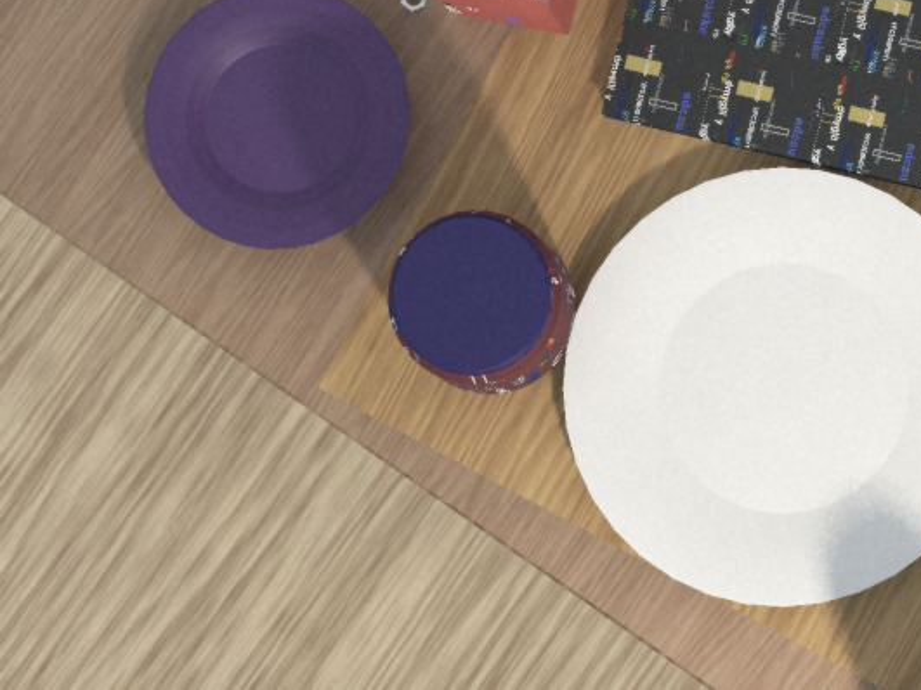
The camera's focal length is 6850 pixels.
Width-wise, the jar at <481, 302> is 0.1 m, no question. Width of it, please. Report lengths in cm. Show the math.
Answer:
Actual size = 10.0 cm (as stated)
No estimate is needed, so the answer is 10.0 cm.
